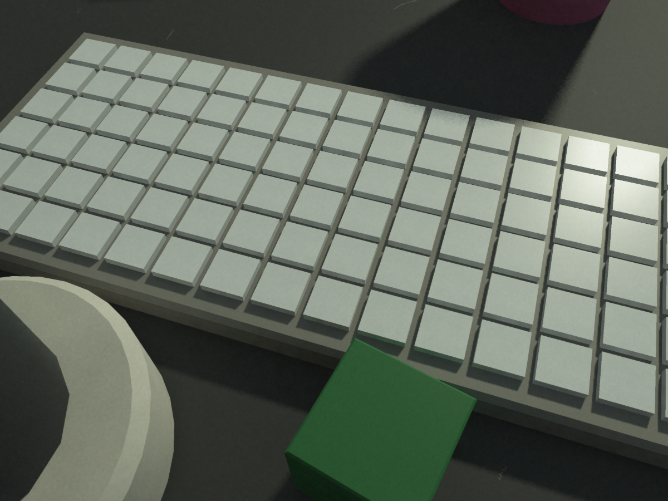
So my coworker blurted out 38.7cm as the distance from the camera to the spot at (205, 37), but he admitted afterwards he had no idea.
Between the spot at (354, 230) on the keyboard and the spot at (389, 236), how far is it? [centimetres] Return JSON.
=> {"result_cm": 1.3}
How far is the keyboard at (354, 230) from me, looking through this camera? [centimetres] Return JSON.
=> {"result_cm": 21.4}
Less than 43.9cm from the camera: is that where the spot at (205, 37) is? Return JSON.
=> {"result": true}
